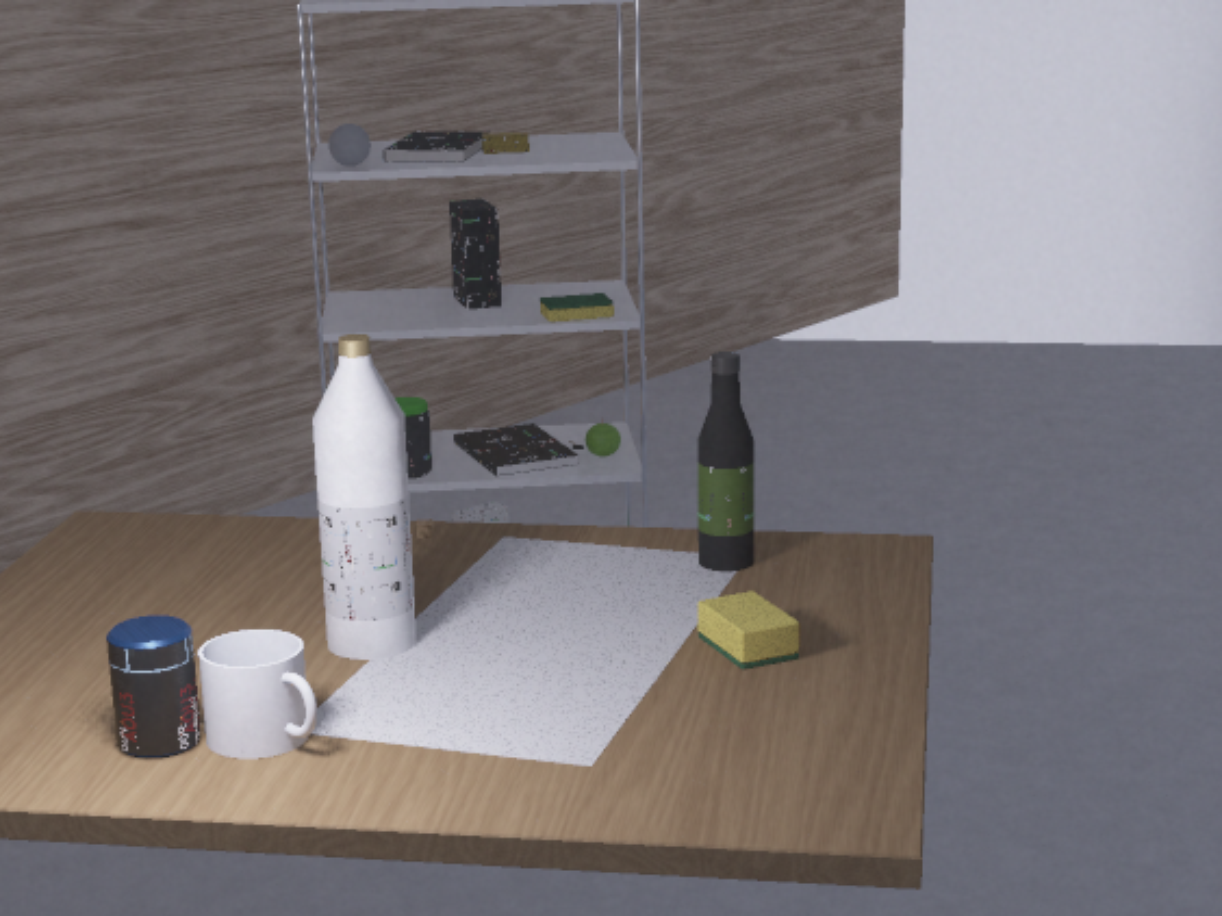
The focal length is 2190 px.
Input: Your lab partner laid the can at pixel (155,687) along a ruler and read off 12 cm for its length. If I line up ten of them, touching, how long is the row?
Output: 120 cm.
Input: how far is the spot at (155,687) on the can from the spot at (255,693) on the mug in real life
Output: About 9 cm.
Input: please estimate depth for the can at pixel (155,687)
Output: About 187 cm.
